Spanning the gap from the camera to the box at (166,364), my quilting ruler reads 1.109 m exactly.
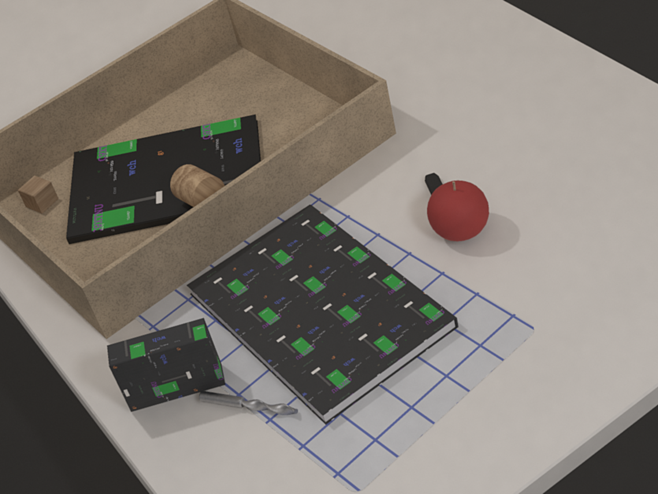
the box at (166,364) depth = 1.109 m
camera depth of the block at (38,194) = 1.36 m
